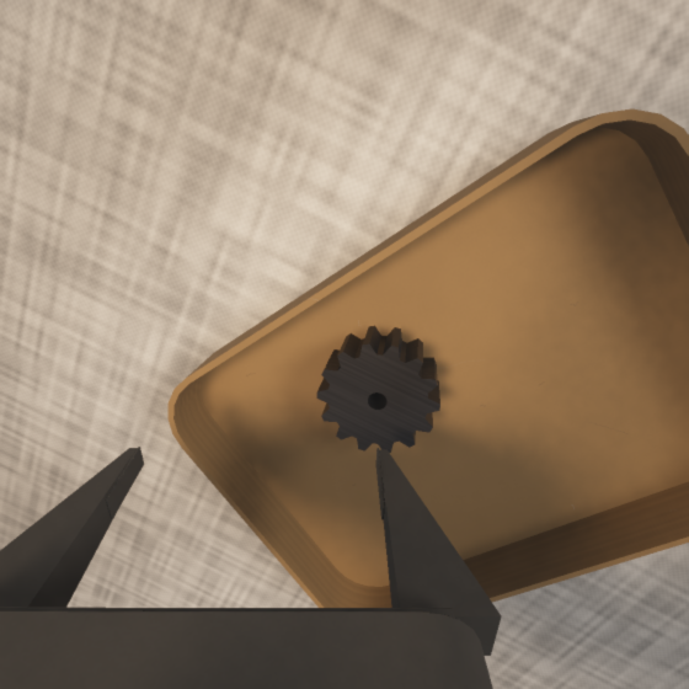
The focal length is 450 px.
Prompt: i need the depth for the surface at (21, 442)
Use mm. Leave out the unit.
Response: 260

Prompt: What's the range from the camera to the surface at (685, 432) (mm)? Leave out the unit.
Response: 190

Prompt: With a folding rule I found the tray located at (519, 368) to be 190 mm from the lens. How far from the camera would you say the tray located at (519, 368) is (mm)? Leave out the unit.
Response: 190

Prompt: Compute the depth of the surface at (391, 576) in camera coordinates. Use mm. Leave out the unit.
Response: 123

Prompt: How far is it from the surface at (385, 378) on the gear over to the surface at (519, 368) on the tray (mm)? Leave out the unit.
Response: 59

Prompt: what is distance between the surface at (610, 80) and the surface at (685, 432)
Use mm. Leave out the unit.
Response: 142

